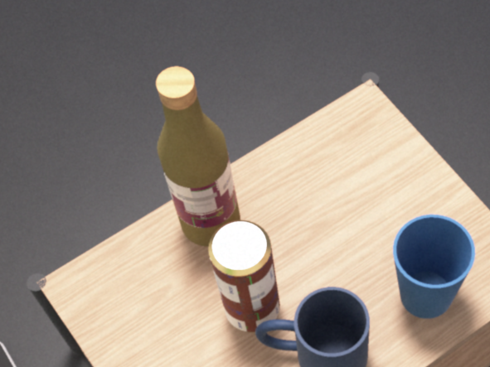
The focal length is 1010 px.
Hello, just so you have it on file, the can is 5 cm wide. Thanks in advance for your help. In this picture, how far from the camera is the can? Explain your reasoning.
True span = 5.0 cm (your figure)
Edge pixels: (216, 280), (274, 271)
Apparent span = √((274 - 216)² + (280 - 271)²) = 59 px
Distance from the camera = focal length × true span / apparent span = 1010 × 5.0 / 59 = 85.6 cm
